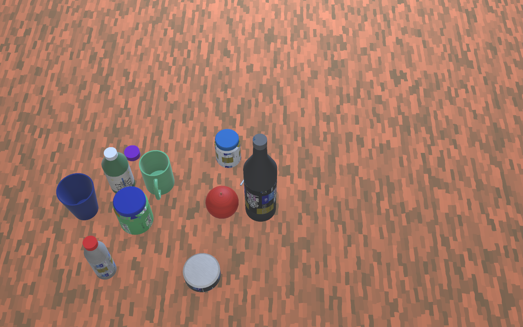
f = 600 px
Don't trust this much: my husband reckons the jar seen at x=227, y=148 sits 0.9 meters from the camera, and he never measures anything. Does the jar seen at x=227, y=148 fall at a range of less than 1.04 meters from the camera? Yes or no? no
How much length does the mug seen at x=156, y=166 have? 0.11 meters
